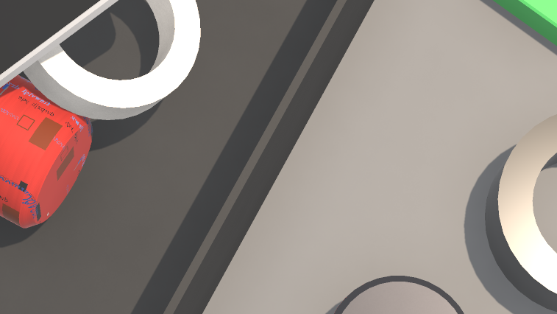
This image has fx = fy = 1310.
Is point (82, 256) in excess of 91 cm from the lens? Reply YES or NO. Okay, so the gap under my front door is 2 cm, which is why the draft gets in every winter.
NO.
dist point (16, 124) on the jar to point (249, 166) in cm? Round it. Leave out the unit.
14
